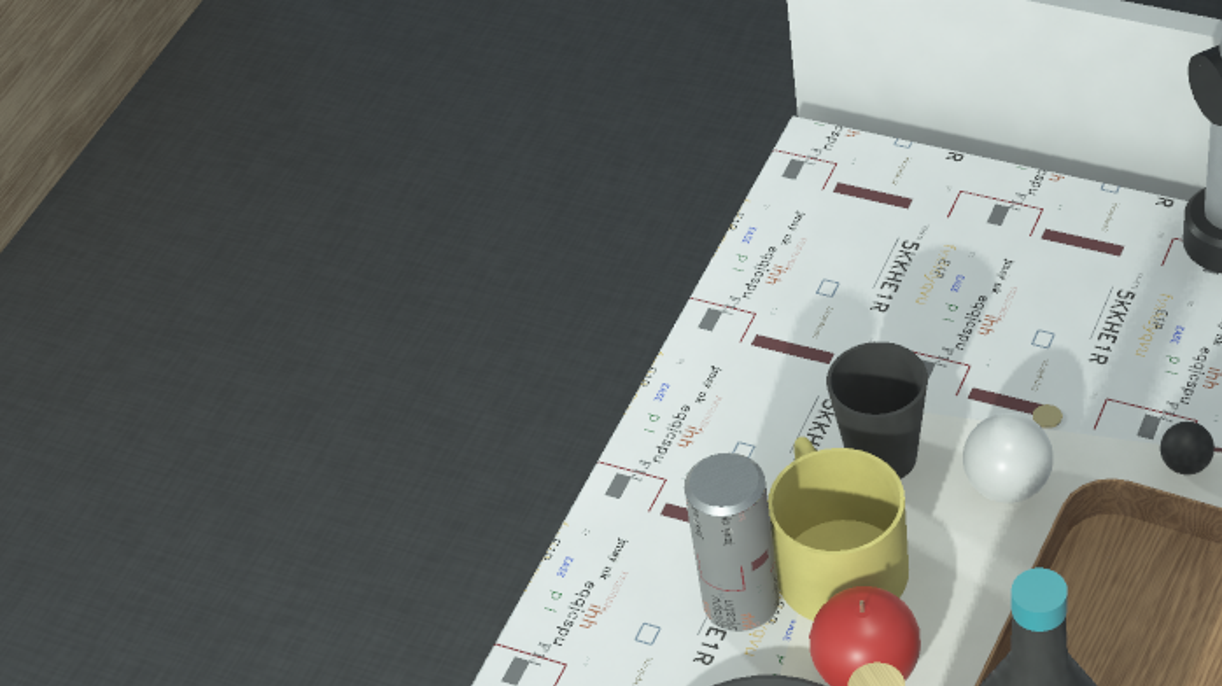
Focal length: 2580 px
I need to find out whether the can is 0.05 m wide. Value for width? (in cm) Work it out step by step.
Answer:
Distance from the camera ≈ 169.1 cm
Opposite edges: (693, 547), (771, 537)
Span in the image = √((771 − 693)² + (547 − 537)²) = 79 px
Physical span = distance from the camera × span in the image ÷ focal length = 169.1 × 79 ÷ 2580 = 5.2 cm
